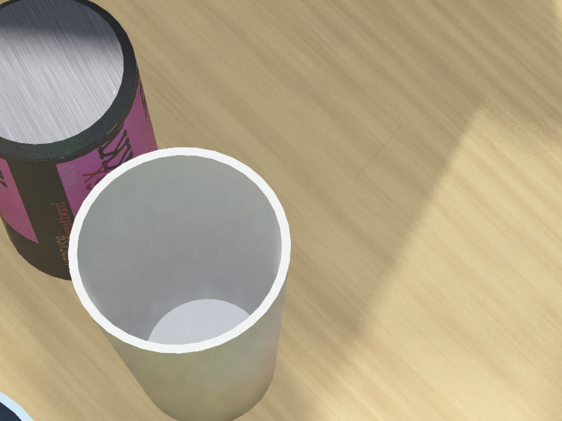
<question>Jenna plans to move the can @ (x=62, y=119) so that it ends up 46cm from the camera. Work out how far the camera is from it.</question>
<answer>~79.7cm</answer>
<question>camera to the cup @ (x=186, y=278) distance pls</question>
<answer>~87.8cm</answer>
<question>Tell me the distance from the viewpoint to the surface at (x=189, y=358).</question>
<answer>~77.8cm</answer>
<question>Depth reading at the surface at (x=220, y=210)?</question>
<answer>~82.9cm</answer>
